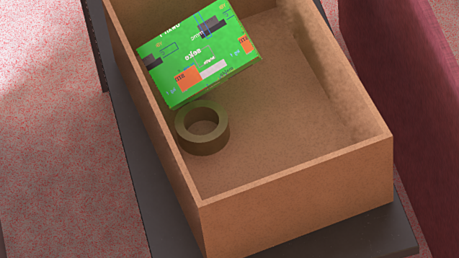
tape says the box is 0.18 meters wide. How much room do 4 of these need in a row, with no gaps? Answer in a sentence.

That would be 0.72 meters.

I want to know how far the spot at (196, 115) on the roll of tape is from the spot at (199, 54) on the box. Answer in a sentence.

I get 0.17 meters.

